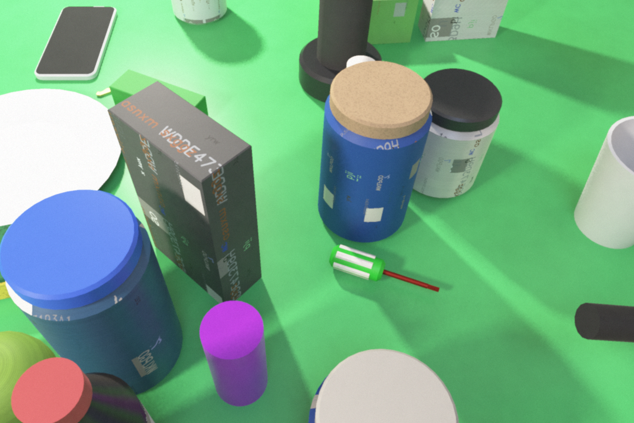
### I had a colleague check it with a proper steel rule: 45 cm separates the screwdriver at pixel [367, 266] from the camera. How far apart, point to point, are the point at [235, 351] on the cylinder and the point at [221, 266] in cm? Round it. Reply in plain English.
Between the point at [235, 351] on the cylinder and the point at [221, 266], the distance is 8 cm.

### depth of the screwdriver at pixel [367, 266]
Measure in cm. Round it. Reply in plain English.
The distance from the camera to the screwdriver at pixel [367, 266] is 45 cm.

